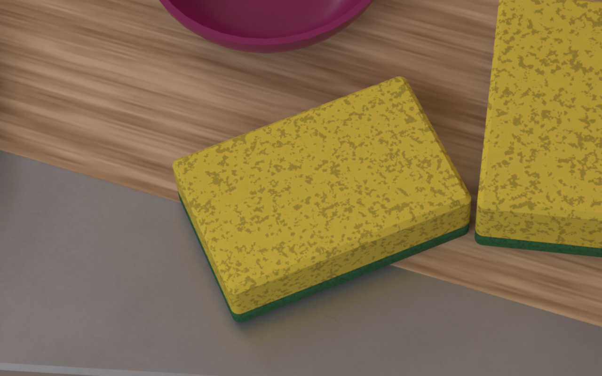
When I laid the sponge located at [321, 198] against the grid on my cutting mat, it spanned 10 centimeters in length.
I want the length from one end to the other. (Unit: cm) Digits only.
10
